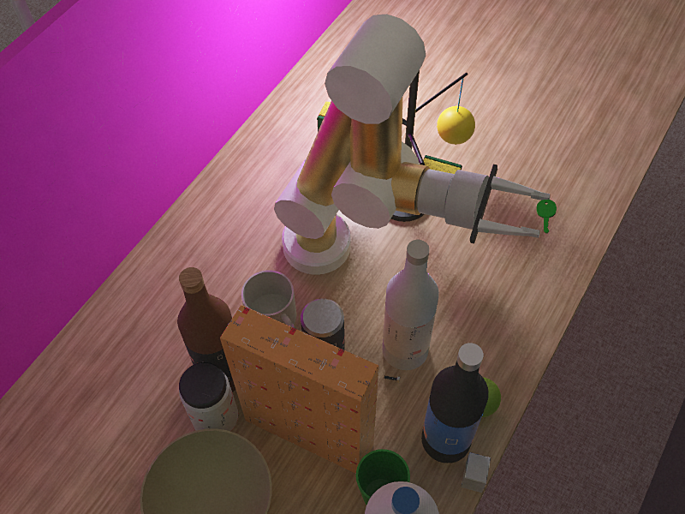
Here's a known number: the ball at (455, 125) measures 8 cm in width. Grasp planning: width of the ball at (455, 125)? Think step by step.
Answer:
Physical span = 8.0 cm, as given
So the width is 8.0 cm.
